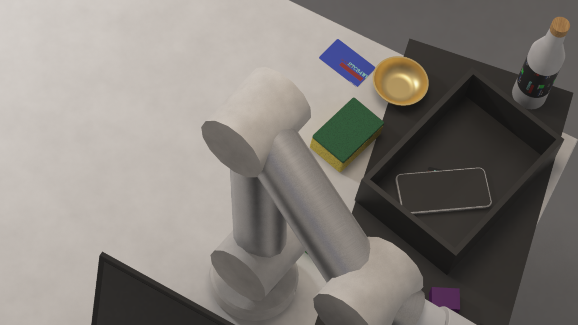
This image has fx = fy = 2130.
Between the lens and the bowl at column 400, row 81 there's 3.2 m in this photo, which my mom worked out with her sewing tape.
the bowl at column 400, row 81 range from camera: 3.2 m.
